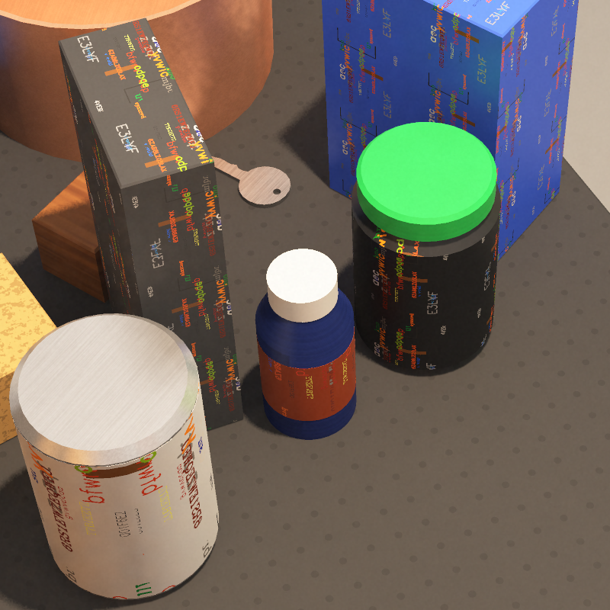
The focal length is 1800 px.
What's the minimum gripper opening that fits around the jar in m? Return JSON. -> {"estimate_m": 0.064}
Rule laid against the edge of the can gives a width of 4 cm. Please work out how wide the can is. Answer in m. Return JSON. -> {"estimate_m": 0.04}
